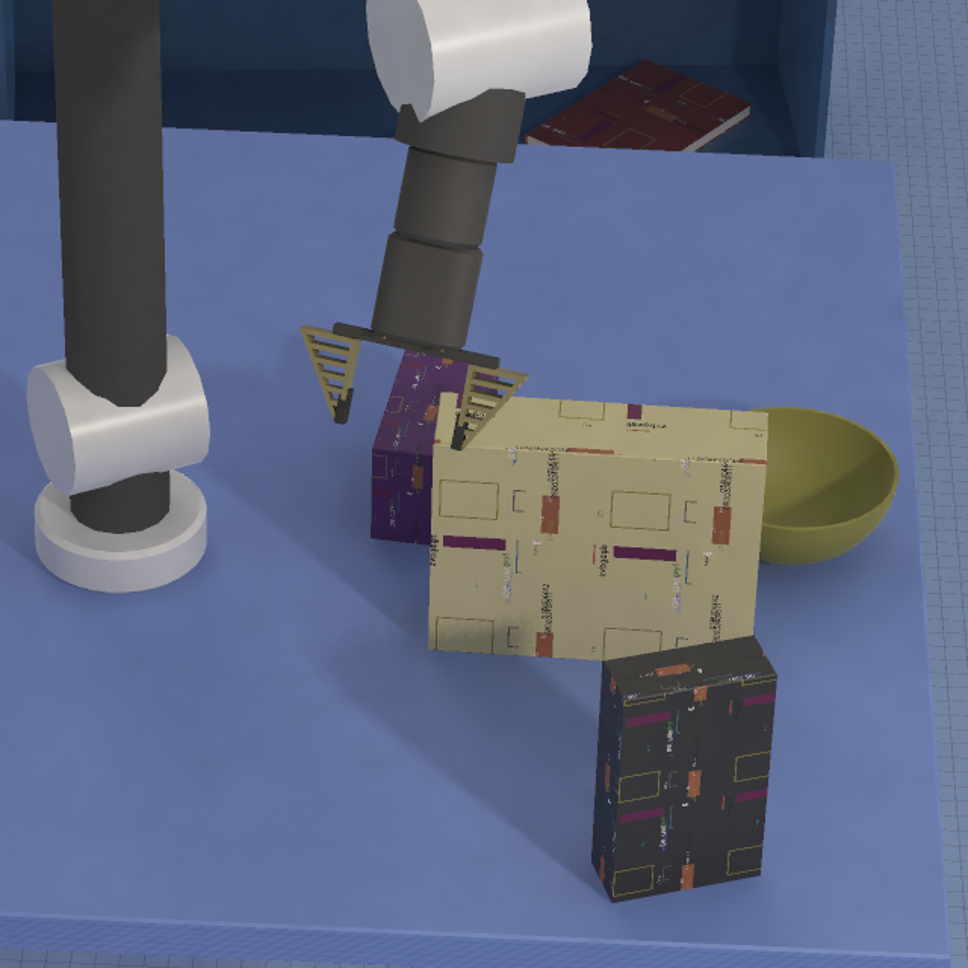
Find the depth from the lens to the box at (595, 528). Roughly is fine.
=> 2.8 m
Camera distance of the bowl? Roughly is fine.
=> 3 m
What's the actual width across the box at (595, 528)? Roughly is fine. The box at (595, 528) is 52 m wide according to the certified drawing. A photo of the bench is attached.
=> It looks closer to 0.2 m, so I'd double-check that 52 m.
